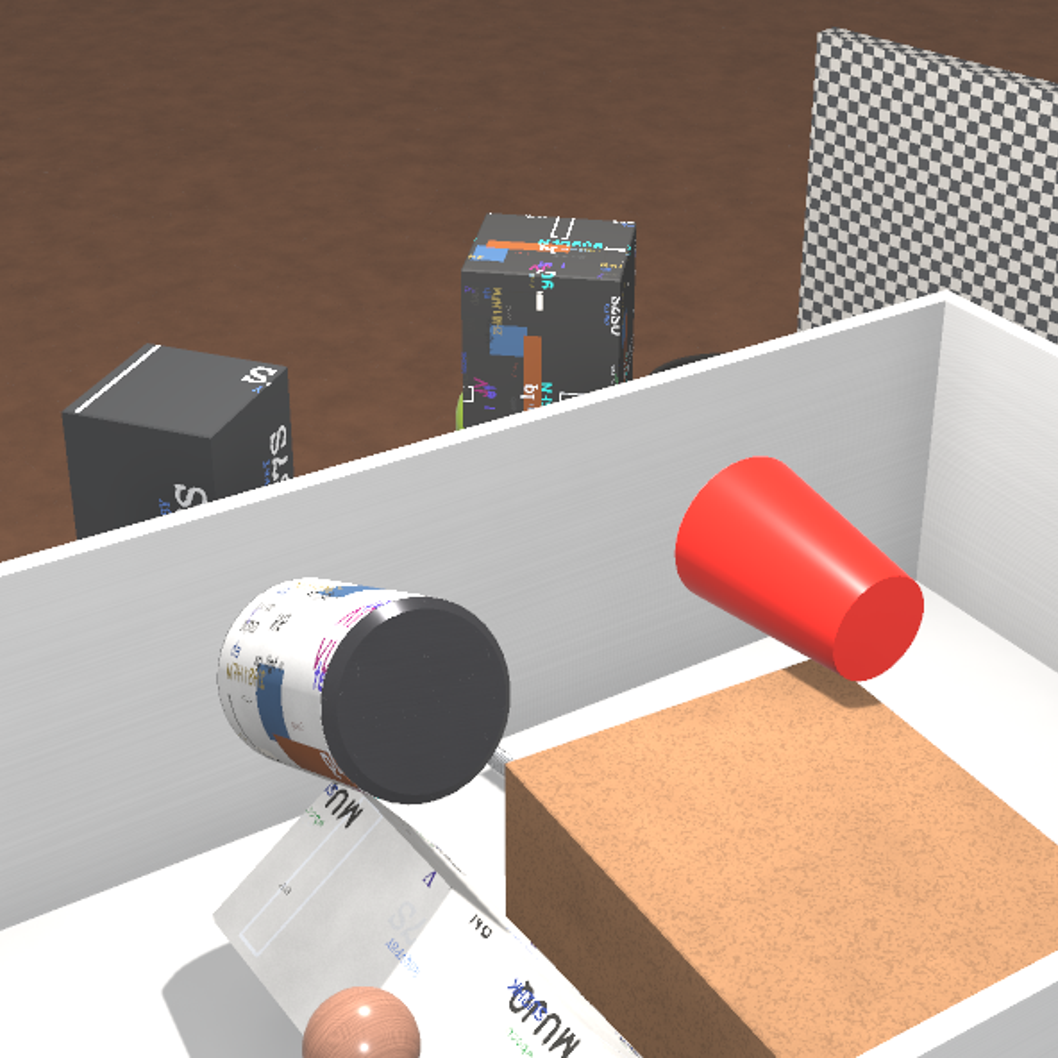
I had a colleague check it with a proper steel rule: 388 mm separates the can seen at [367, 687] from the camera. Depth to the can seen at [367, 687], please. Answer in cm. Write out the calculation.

Distance from the camera = 38.8 cm (from the question)
So the depth is 38.8 cm.
